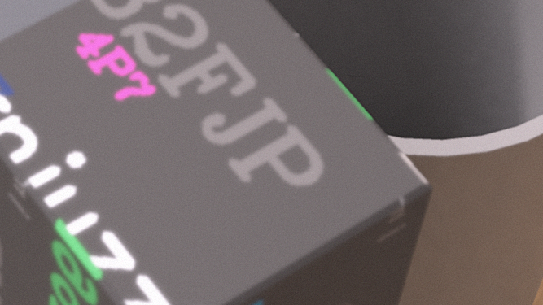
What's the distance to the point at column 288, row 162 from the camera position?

28.1 centimeters

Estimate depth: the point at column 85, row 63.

28.6 centimeters

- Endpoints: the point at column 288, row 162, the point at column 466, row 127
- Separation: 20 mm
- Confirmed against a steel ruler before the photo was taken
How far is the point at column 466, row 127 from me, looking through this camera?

48.2 centimeters

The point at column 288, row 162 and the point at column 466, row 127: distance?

It looks closer to 20.5 centimeters, so I'd double-check that 20 mm.

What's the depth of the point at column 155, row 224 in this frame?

27.4 centimeters

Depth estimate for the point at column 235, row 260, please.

27.3 centimeters

